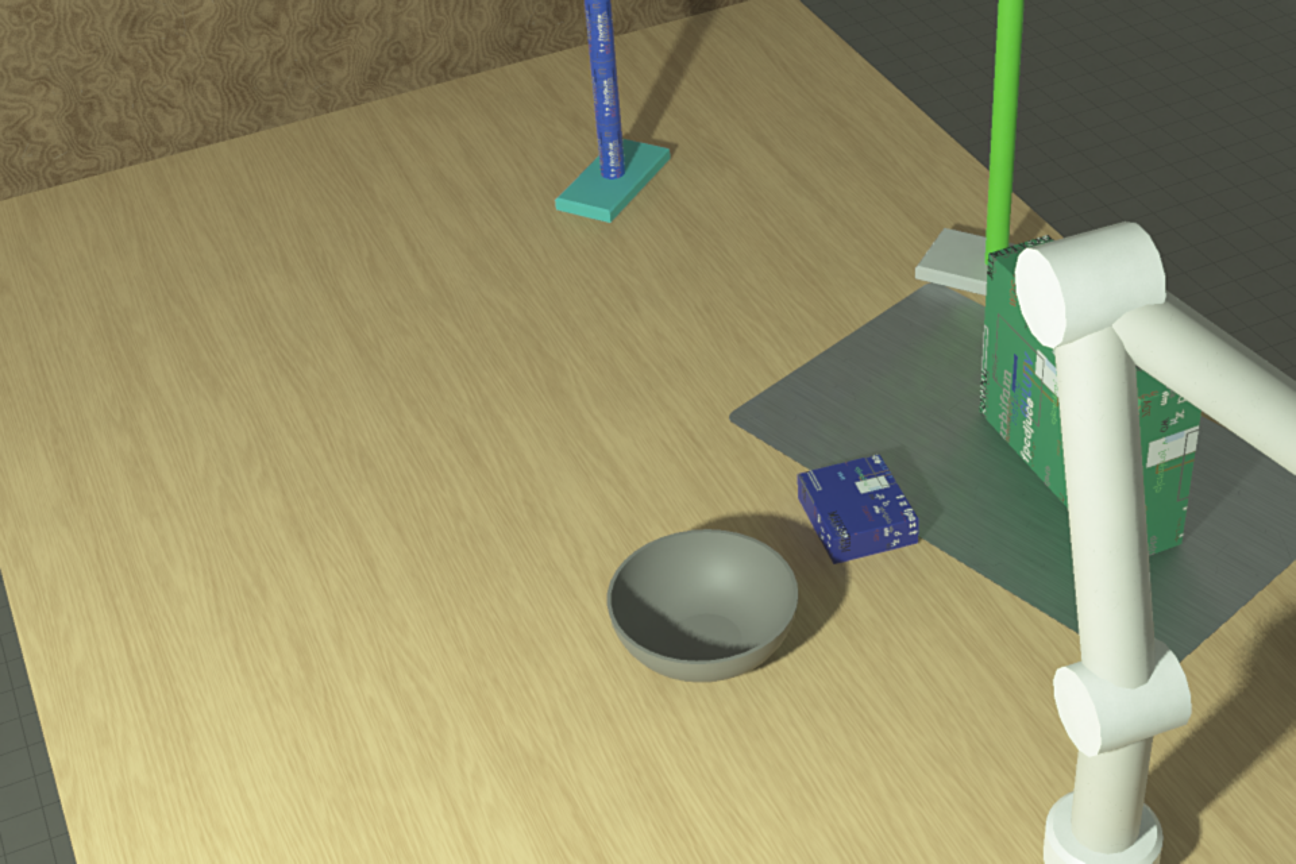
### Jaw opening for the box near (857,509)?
0.07 m

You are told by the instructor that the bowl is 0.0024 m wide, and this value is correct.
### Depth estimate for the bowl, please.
1.48 m

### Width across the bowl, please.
It looks closer to 0.14 m, so I'd double-check that 0.0024 m.

